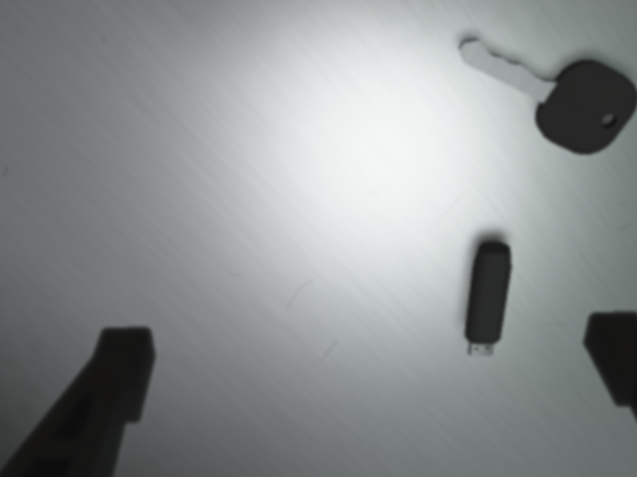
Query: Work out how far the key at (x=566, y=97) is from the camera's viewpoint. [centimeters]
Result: 19
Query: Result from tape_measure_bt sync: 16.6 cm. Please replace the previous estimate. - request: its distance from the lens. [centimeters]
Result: 16.6
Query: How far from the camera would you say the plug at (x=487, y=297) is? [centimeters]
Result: 19
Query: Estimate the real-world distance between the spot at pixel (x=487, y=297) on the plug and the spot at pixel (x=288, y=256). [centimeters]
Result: 5.3
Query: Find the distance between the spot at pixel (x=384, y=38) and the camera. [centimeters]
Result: 16.1
